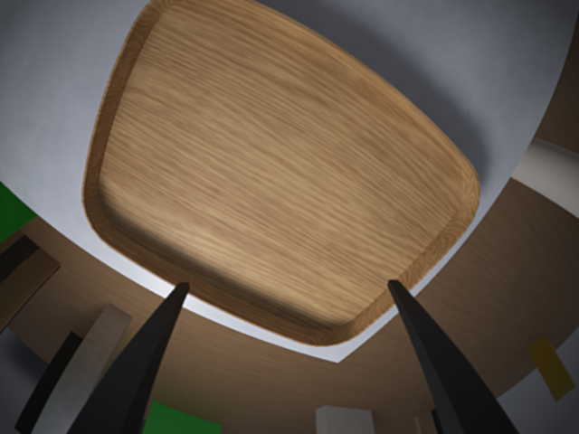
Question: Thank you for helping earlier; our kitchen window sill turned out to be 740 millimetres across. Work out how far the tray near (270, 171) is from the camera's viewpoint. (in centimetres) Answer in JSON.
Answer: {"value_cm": 18.6}

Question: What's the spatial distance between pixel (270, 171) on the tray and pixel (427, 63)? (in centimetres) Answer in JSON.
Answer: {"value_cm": 15}

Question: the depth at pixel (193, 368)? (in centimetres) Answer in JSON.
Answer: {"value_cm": 145.1}

